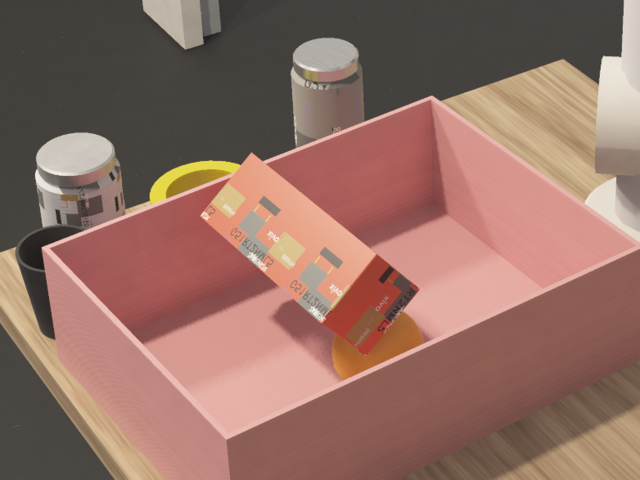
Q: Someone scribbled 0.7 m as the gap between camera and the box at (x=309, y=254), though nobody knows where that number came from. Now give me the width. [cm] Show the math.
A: Depth ~ 160.2 cm
Edges: (282, 287), (335, 221)
Size in the image = sqrt((335 - 282)**2 + (287 - 221)**2) = 85 px
Focal length ~ 1990 px
Real size = depth * size in the image / focal length = 160.2 * 85 / 1990 = 6.8 cm
